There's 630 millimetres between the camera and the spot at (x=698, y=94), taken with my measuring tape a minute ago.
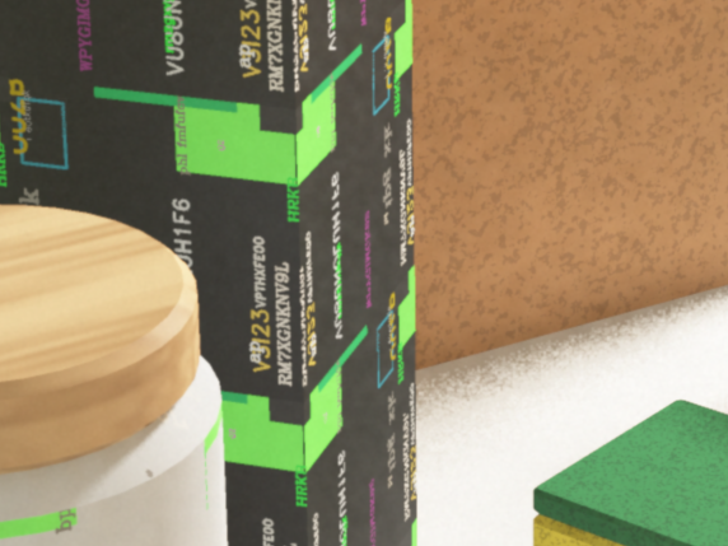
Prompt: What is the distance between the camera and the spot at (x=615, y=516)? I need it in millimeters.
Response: 519

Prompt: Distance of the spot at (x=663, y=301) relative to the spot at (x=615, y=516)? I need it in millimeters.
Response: 131

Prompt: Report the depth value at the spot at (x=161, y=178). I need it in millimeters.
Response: 470

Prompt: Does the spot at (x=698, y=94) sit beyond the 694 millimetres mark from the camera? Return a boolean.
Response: false

